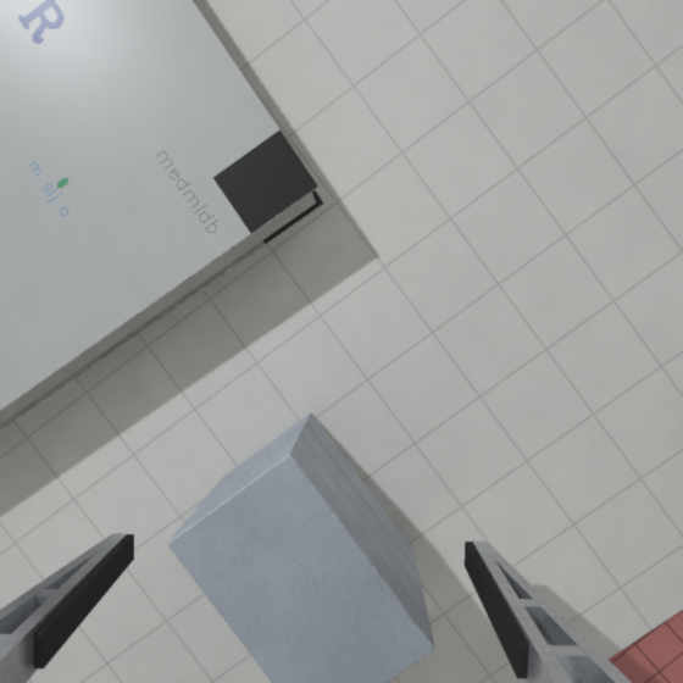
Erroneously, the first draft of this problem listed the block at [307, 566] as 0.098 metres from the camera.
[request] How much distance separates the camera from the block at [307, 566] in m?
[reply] 0.118 metres
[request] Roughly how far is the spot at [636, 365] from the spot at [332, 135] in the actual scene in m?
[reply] 0.12 metres
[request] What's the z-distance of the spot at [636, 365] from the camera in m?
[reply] 0.162 metres
